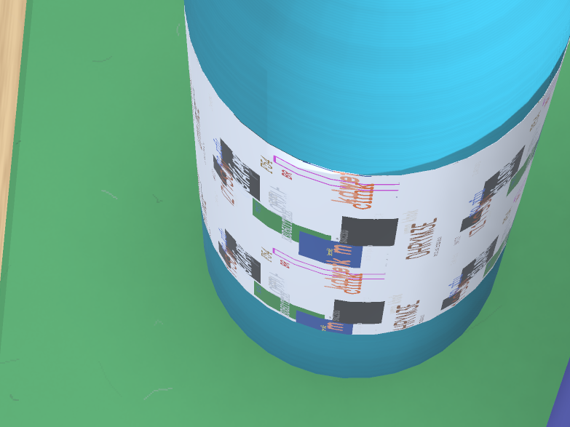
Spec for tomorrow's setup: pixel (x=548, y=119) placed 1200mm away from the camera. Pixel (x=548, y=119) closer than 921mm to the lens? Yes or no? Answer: yes
